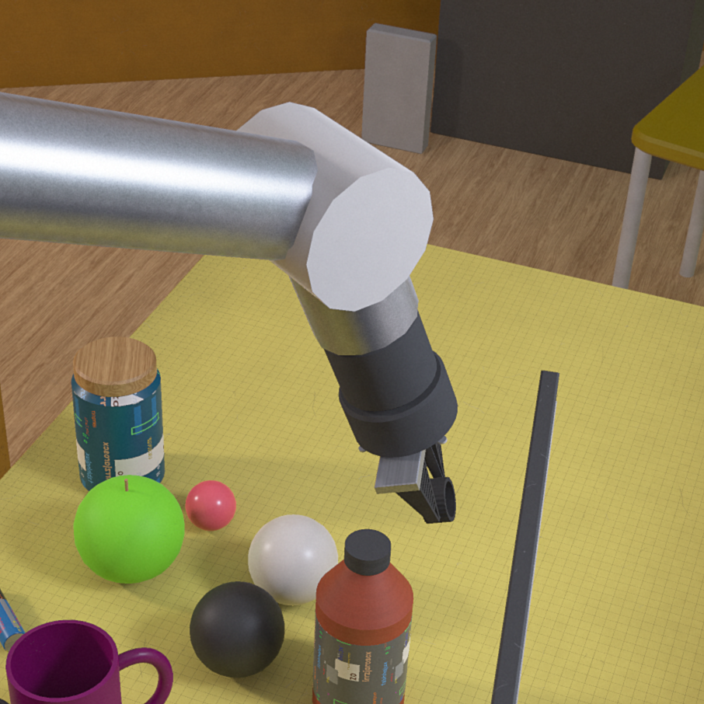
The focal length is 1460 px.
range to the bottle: 37.1in
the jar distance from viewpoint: 44.1in
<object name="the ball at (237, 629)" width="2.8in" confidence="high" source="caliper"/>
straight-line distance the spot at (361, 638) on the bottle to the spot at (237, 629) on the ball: 4.2in
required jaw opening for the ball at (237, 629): 2.8in
